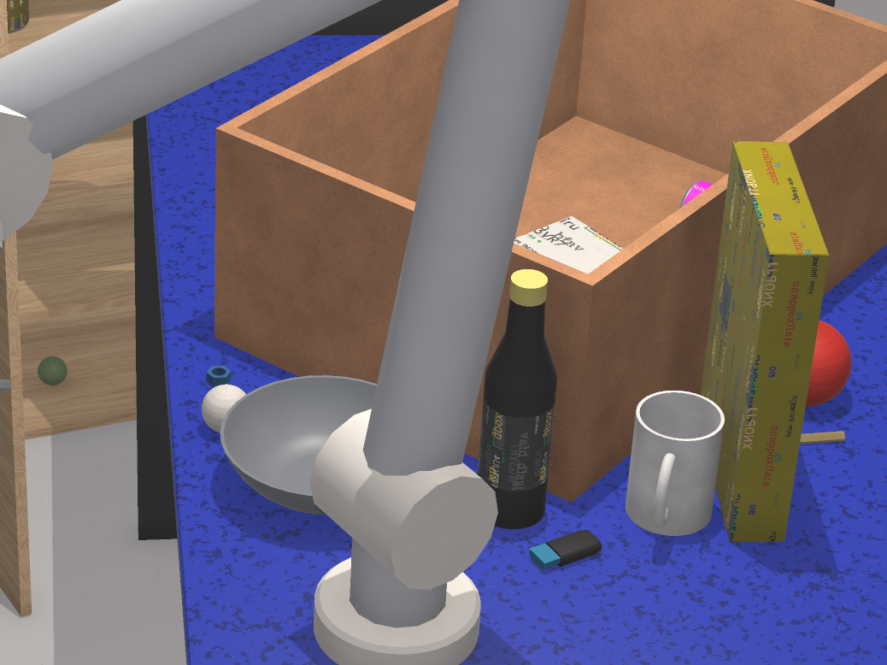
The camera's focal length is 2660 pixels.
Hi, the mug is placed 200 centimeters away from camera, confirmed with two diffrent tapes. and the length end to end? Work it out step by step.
Distance ≈ 200.0 cm (given)
Opposite edges: (665, 534), (683, 391)
Size in pixels = √((683 − 665)² + (534 − 391)²) = 144 px
Physical size = distance × size in pixels / focal length = 200.0 × 144 / 2660 = 10.8 cm
